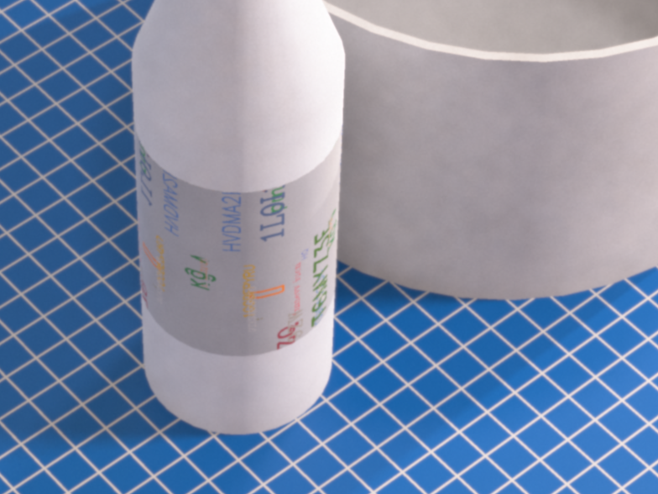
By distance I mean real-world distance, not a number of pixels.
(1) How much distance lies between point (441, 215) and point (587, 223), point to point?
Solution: Approximately 1.8 inches
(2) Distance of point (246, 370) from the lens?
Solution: Approximately 32.7 inches
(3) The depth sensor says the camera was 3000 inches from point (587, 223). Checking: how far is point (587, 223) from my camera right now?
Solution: Roughly 34.2 inches. The 3000 inches figure must have the wrong number or unit.
